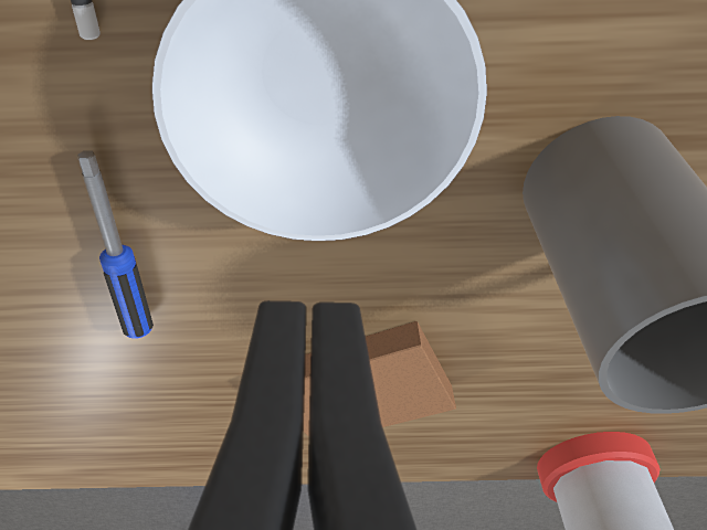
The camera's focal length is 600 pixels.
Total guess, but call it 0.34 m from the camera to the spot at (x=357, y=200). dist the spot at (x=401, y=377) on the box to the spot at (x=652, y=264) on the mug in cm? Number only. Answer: 19.3
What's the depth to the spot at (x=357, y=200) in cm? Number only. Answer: 28.1
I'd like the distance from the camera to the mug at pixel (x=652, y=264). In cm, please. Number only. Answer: 22.1
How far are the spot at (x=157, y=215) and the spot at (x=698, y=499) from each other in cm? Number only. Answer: 262.5
